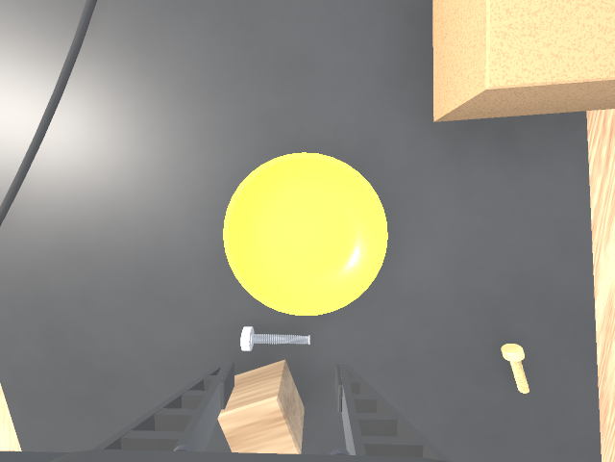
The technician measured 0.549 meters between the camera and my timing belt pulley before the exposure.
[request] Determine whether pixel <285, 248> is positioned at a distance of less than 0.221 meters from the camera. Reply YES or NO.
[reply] YES
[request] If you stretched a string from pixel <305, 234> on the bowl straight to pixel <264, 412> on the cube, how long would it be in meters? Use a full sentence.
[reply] The Euclidean distance from pixel <305, 234> on the bowl to pixel <264, 412> on the cube measures 0.101 meters.
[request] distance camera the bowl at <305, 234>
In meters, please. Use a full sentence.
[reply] The bowl at <305, 234> sits 0.178 meters from the camera.
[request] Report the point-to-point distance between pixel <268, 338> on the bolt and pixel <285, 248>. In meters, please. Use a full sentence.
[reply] Pixel <268, 338> on the bolt and pixel <285, 248> are 0.057 meters apart.
